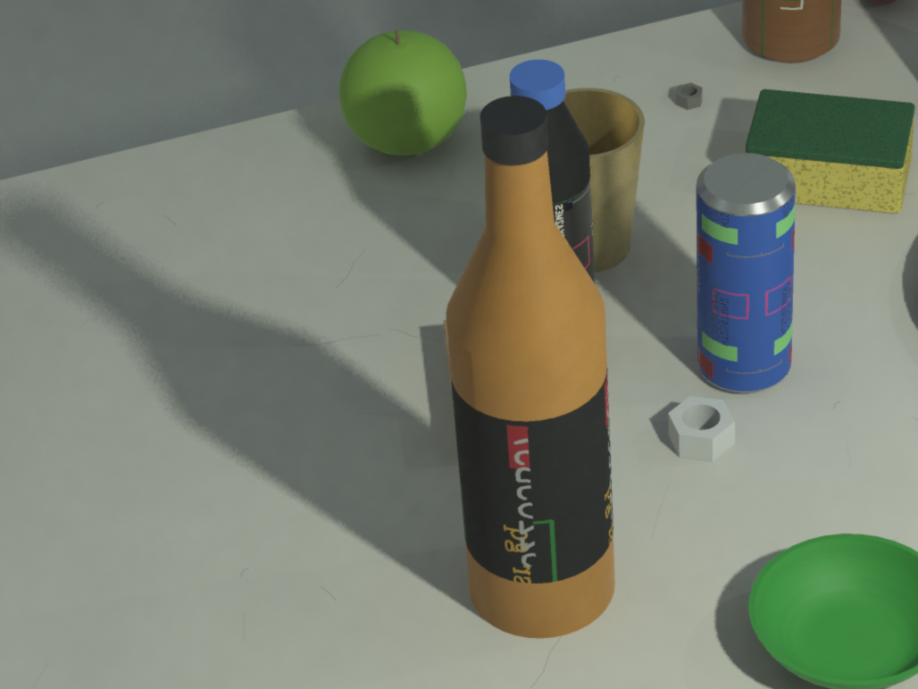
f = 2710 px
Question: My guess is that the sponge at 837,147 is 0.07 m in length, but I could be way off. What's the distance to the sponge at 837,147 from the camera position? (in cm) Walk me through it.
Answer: True size ≈ 9.9 cm
Endpoints: (746, 143), (911, 158)
Size in pixels = √((911 - 746)² + (158 - 143)²) = 166 px
Depth = focal length · true size / size in pixels = 2710 · 9.9 / 166 = 161.6 cm
